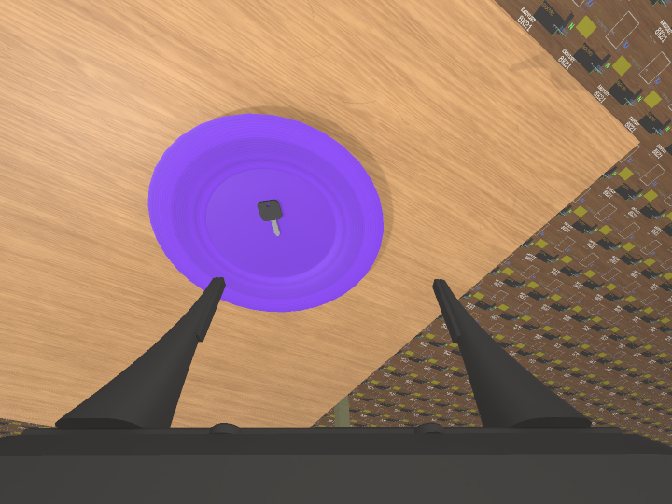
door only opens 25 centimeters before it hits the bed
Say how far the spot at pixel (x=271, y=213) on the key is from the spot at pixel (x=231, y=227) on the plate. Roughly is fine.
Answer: 5 centimeters.
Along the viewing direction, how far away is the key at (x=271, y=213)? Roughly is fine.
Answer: 32 centimeters.
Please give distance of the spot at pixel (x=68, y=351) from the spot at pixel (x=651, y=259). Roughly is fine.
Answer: 203 centimeters.
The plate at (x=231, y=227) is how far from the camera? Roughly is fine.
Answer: 33 centimeters.
